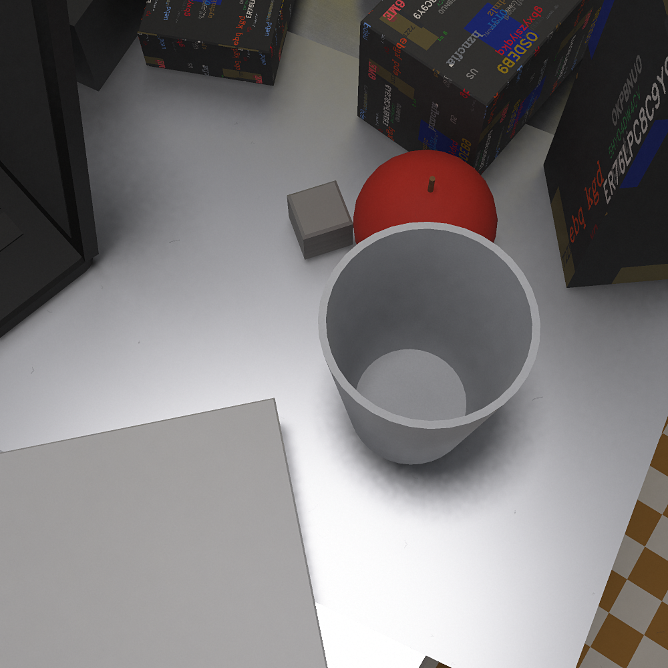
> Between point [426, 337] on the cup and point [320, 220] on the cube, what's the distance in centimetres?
about 7.5 centimeters
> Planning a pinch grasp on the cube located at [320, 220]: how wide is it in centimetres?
about 2.8 centimeters
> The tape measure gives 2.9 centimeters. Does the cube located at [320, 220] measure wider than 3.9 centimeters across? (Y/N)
N
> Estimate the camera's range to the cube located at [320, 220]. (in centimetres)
about 51.1 centimeters
